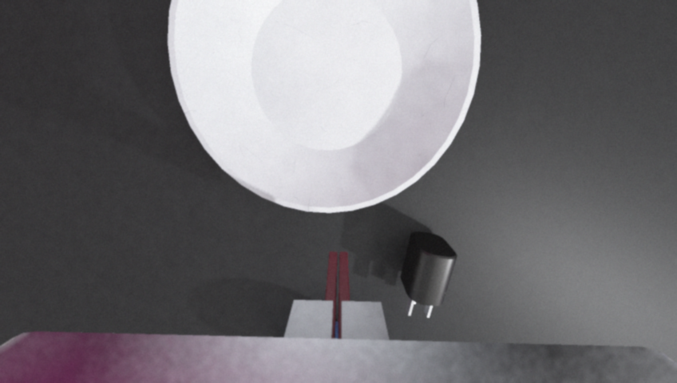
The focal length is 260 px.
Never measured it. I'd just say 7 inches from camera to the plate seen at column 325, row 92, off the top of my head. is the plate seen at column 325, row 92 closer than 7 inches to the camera Yes.
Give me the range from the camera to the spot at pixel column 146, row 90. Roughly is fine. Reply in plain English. Approximately 6 inches.
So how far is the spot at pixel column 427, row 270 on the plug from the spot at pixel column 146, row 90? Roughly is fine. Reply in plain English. Straight line: 8 inches.
